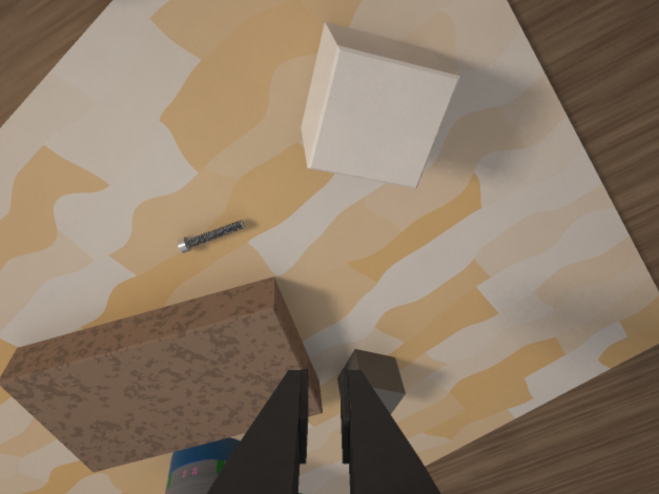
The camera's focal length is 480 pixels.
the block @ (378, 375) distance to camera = 23.8 cm
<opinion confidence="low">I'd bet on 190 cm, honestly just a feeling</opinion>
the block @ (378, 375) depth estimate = 23.8 cm
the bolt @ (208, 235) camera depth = 19.5 cm
